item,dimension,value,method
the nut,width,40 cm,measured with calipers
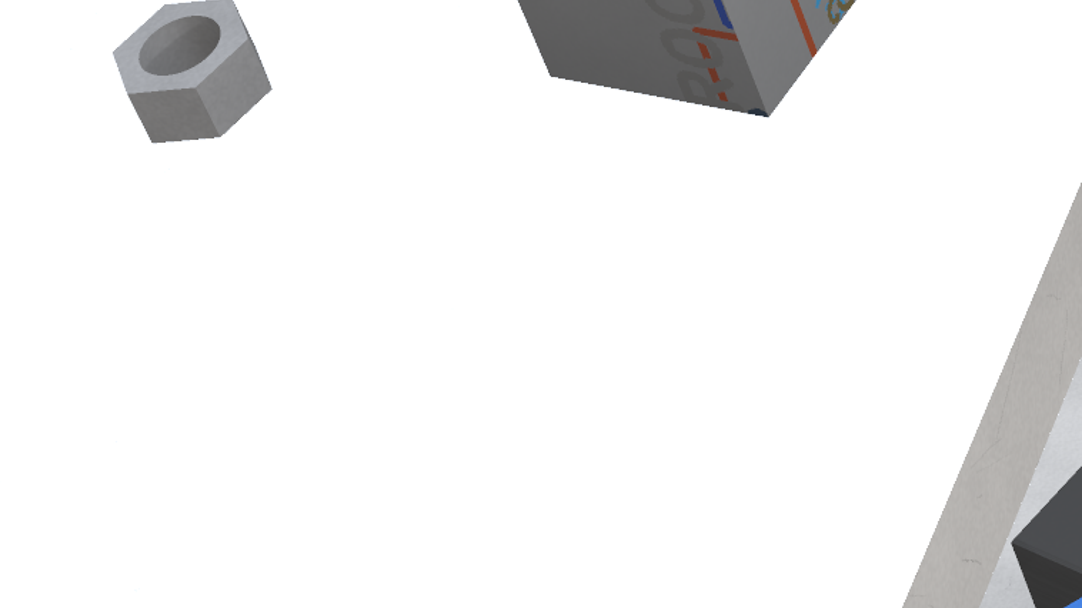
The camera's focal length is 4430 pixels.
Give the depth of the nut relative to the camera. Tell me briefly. That's 63.7 cm.
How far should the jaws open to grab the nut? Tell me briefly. I think there's been a mix-up: it looks like 2 cm, not 40 cm.
